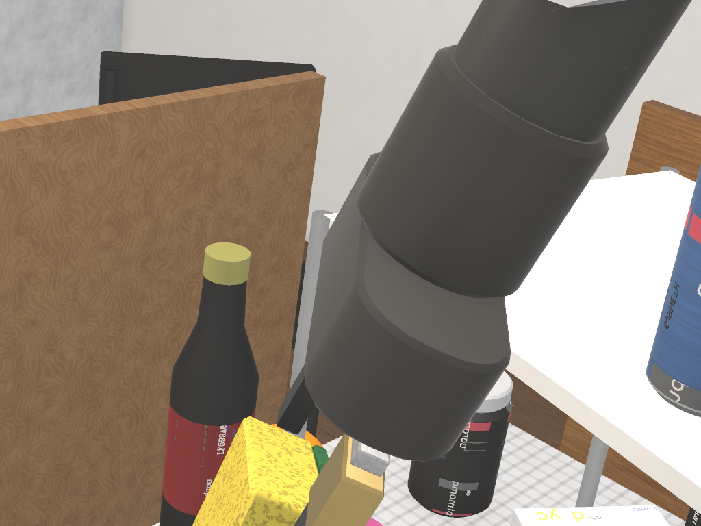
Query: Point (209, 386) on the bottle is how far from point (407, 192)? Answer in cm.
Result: 48.4 centimetres
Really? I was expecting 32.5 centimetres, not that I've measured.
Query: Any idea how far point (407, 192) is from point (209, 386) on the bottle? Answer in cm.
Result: 48.4 centimetres
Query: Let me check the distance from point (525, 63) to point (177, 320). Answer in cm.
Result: 85.6 centimetres
